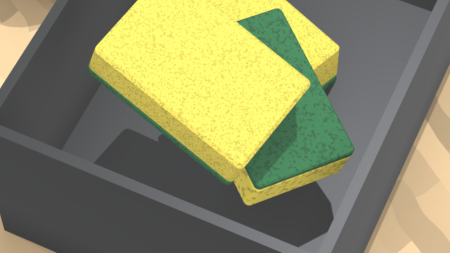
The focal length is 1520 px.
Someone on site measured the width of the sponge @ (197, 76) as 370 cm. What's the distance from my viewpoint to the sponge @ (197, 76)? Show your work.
370 cm can't be right, so I'll go by the picture.
Real size: about 10.4 cm
Opposite edges: (123, 15), (270, 135)
Size in the image = sqrt((270 - 123)^2 + (135 - 15)^2) = 190 px
Depth = focal length * real size / size in the image = 1520 * 10.4 / 190 = 83.2 cm
